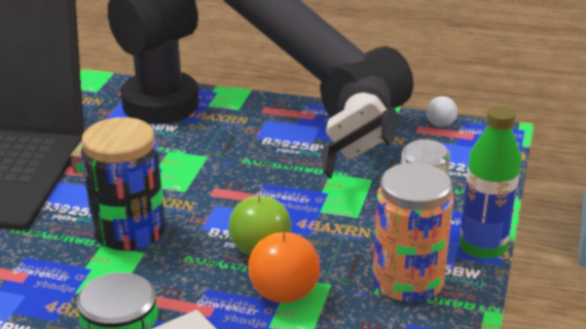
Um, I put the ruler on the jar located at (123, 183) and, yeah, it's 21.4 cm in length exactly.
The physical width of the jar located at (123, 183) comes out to 11.8 cm.
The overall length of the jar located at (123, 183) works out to 21.4 cm.
